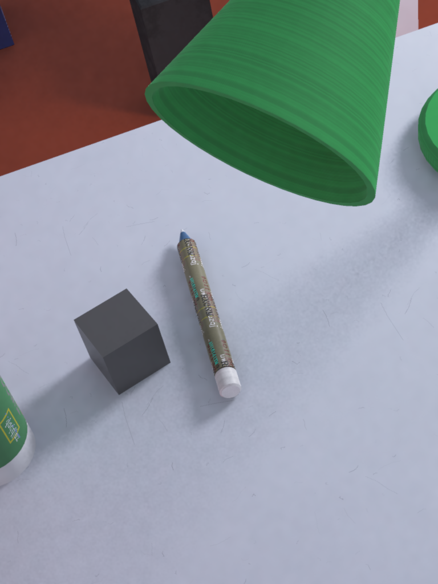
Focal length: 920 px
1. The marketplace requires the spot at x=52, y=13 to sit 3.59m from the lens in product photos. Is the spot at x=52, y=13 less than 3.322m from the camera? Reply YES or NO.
YES
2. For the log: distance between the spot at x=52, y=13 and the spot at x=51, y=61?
The distance is about 0.25m.
